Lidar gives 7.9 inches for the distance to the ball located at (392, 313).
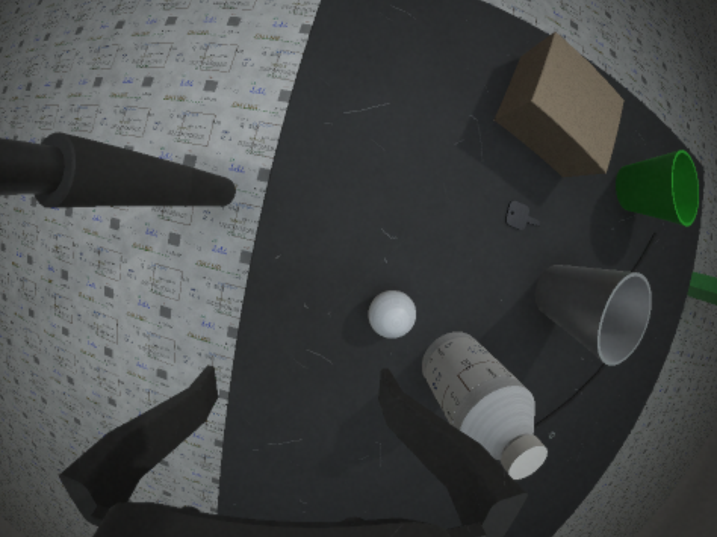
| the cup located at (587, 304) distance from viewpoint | 6.8 inches |
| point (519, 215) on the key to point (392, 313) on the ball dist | 5.1 inches |
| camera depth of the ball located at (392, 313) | 7.9 inches |
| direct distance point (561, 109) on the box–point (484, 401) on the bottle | 7.4 inches |
